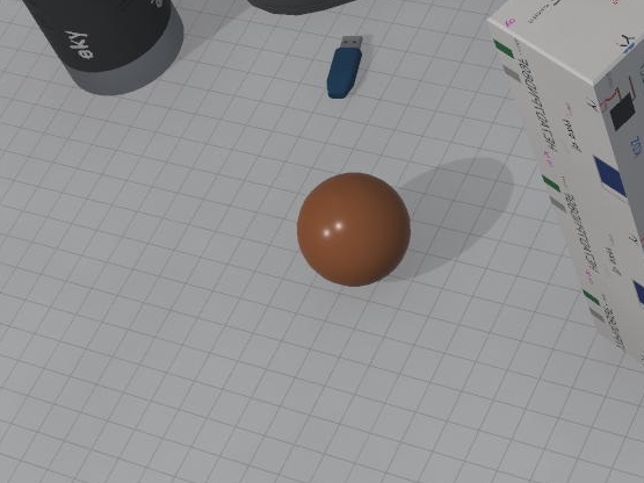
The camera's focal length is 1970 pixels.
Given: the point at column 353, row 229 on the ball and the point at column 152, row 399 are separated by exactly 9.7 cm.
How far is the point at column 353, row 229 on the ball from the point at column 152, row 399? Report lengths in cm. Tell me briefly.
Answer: Using the given value, 9.7 cm.
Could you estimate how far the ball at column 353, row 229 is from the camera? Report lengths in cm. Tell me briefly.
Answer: It's 66.8 cm away.
